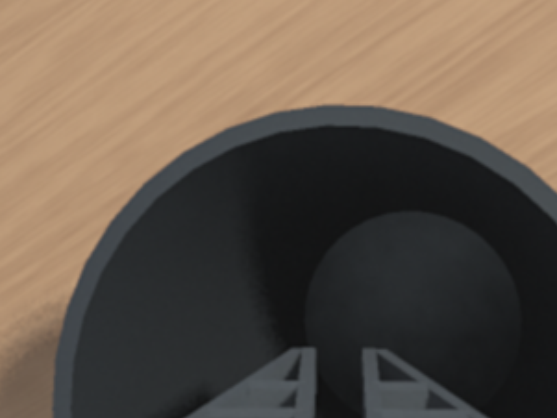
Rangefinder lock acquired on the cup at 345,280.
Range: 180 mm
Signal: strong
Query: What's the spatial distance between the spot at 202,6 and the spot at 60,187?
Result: ~51 mm
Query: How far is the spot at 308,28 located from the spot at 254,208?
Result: ~67 mm
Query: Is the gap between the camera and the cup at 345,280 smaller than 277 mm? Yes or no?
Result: Yes
